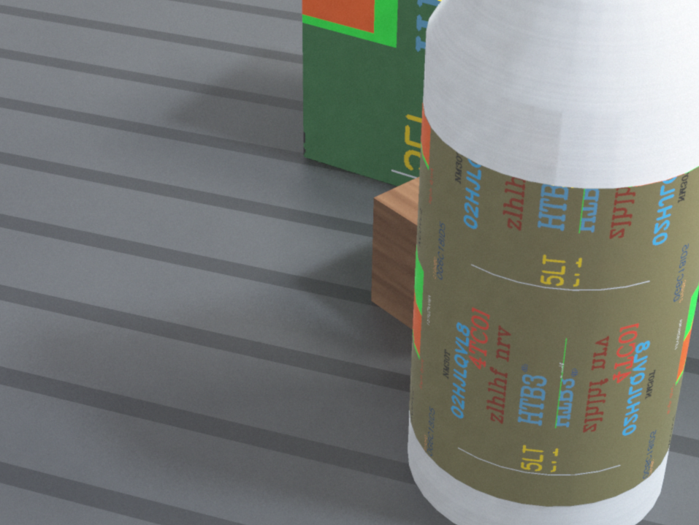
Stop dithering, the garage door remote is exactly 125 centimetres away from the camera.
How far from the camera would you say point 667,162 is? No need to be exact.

30 centimetres

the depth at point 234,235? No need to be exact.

47 centimetres

